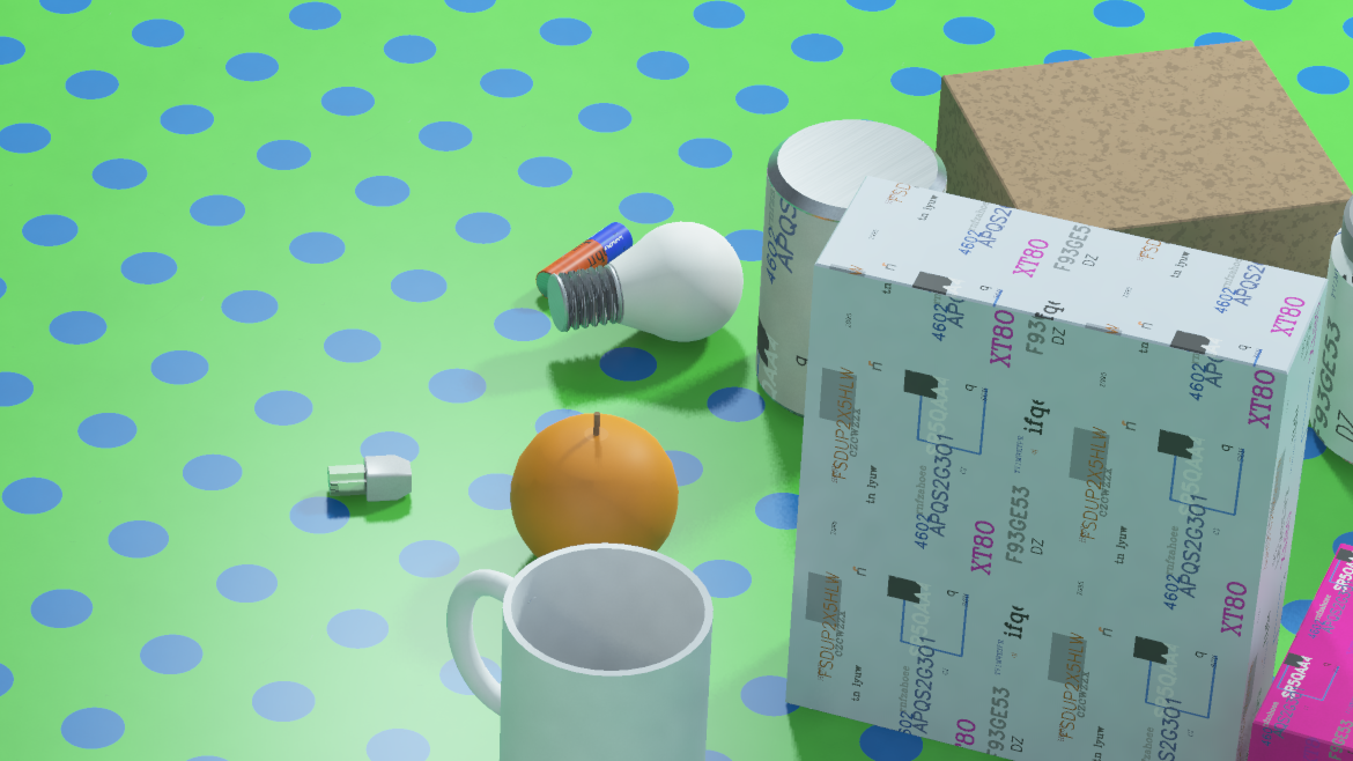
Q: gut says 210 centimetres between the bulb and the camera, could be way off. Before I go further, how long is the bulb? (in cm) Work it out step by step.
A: Depth ~ 209.7 cm
Edge pixels: (548, 281), (742, 281)
Span in the image = 742 - 548 = 194 px
Focal length ~ 4970 px
Physical span = depth * span in the image / focal length = 209.7 * 194 / 4970 = 8.2 cm
